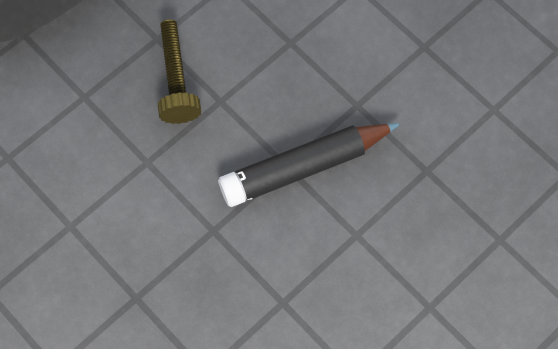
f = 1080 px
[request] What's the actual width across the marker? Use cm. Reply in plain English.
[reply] roughly 1.4 cm
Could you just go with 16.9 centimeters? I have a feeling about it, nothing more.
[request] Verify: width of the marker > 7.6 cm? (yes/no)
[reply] No.
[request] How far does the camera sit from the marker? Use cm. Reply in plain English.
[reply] It's roughly 47.6 cm from the lens.
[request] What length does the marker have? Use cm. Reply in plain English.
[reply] around 8.6 cm
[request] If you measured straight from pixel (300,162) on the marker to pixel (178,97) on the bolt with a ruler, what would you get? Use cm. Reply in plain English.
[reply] That's roughly 6.2 cm.
